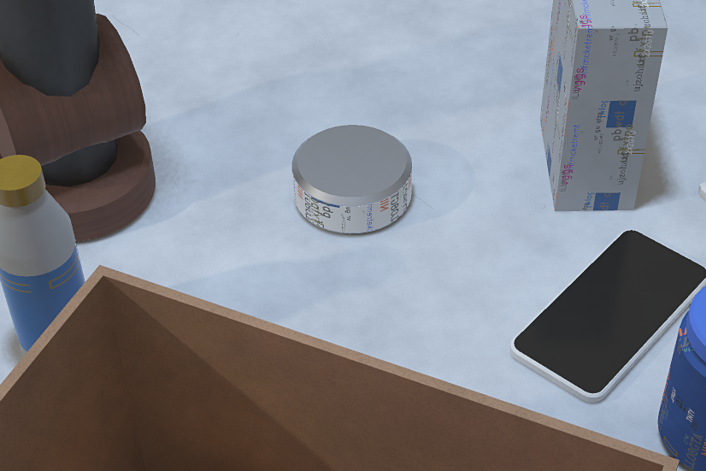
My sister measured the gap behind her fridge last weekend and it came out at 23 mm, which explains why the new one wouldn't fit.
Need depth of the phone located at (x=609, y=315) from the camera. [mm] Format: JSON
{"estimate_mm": 852}
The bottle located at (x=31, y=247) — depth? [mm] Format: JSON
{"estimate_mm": 763}
